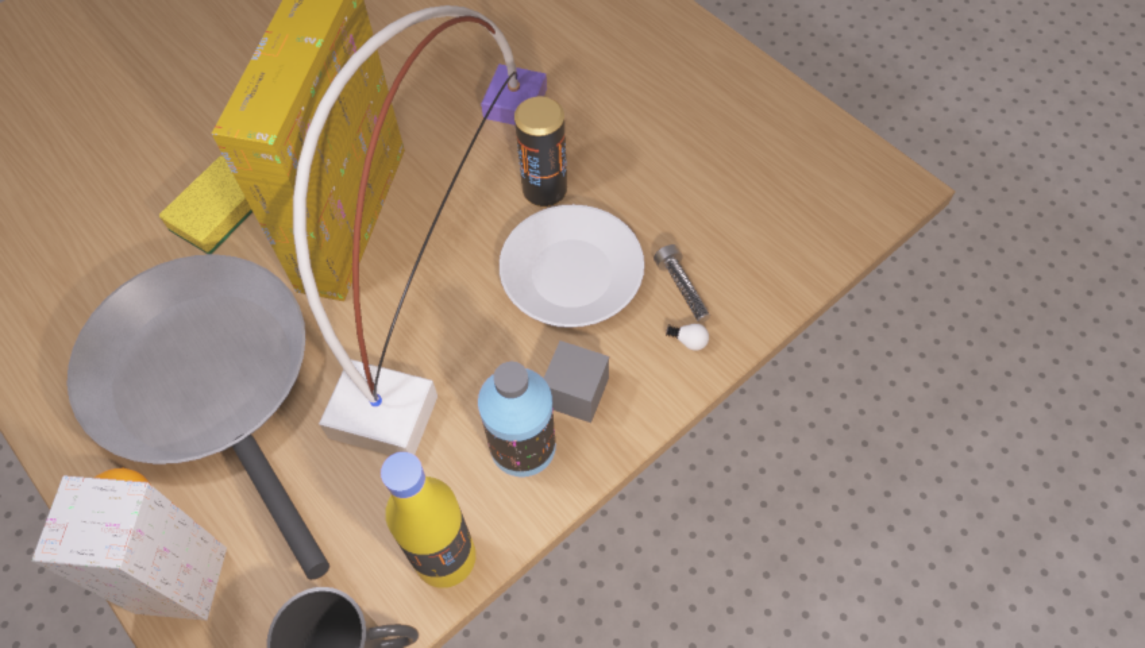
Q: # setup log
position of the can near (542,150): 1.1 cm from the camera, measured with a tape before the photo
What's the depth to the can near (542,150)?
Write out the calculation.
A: 1.1 cm can't be right, so I'll go by the picture.
True size ≈ 5.0 cm
Edge pixels: (518, 153), (564, 150)
Size in the image = √((564 - 518)² + (153 - 150)²) = 46 px
Focal length ≈ 940 px
Depth = focal length × true size / size in the image = 940 × 5.0 / 46 = 102.2 cm
